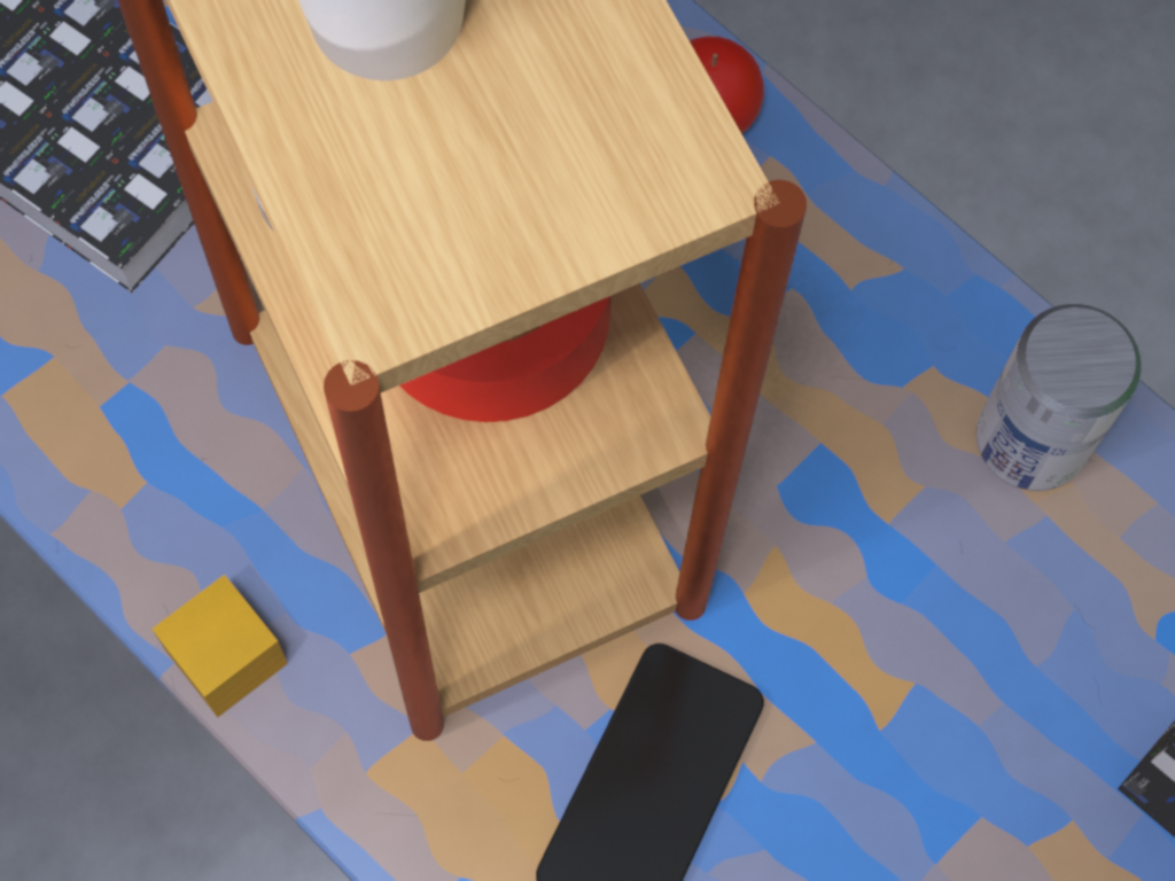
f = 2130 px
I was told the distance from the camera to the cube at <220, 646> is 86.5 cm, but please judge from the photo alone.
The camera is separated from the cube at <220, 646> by 113.7 cm.
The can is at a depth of 111.7 cm.
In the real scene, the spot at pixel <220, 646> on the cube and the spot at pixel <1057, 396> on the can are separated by 46.1 cm, point to point.
